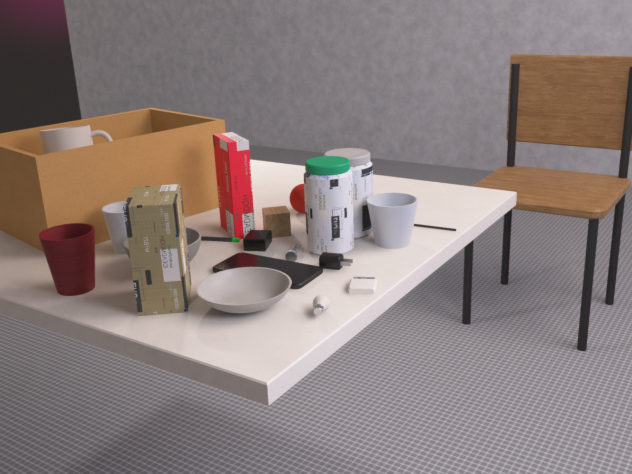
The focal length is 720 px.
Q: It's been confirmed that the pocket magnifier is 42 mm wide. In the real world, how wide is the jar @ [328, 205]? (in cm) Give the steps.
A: Depth: about 112.8 cm
Endpoints: (305, 206), (352, 204)
Span in pixels = sqrt((352 - 305)^2 + (206 - 204)^2) = 47 px
True span = depth * span in pixels / focal length = 112.8 * 47 / 720 = 7.4 cm
